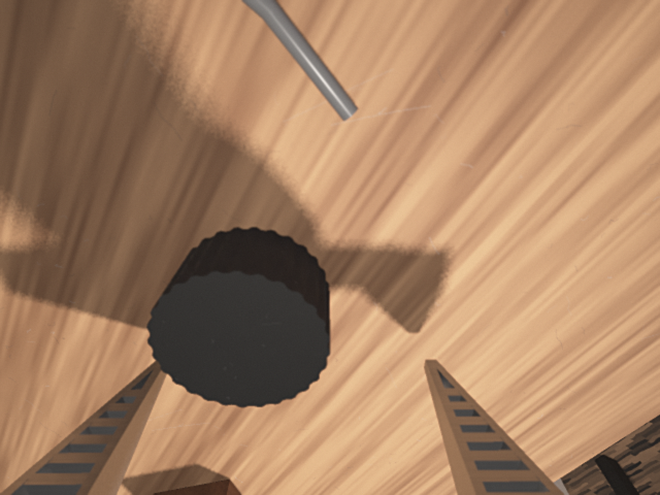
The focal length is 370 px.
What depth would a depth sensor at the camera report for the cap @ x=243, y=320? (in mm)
106 millimeters

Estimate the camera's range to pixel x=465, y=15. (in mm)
94 millimeters

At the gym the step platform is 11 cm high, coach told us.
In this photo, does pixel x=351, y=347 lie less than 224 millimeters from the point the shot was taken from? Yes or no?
Yes

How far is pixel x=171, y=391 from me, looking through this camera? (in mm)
159 millimeters

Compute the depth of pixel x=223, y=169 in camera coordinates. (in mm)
112 millimeters

